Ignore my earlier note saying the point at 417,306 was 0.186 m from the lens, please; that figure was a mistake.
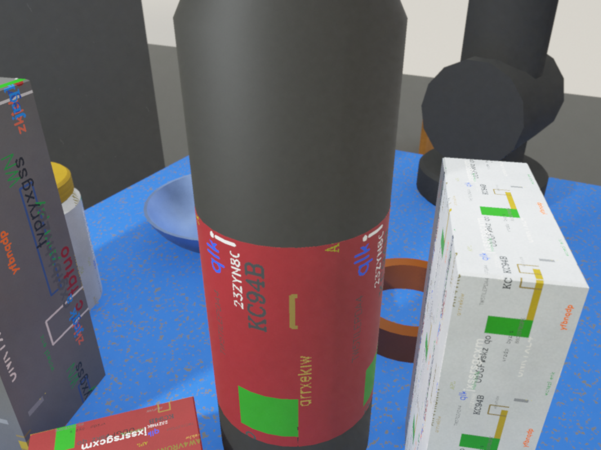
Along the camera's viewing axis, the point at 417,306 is 0.412 m out.
